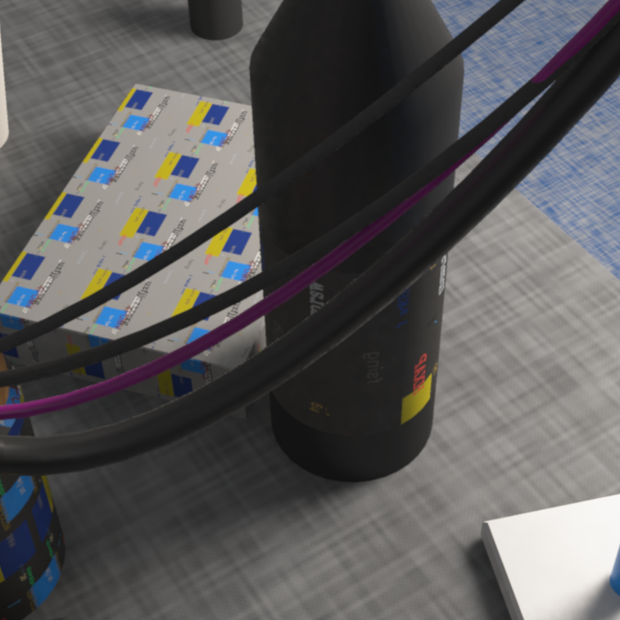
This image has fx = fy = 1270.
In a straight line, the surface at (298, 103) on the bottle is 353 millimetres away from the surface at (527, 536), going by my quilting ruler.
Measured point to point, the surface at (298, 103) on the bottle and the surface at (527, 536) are 353 millimetres apart.
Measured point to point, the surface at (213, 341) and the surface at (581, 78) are 197 millimetres apart.
